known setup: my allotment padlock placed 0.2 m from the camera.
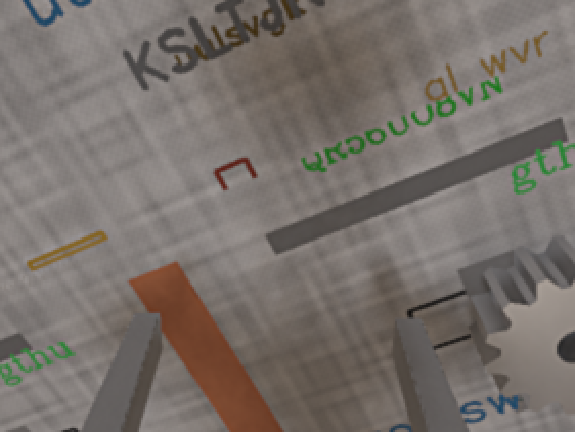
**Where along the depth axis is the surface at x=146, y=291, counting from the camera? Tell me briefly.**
The depth is 0.201 m.

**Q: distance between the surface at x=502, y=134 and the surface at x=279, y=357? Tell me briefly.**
0.11 m

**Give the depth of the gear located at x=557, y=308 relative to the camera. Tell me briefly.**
Roughly 0.18 m from the viewpoint.

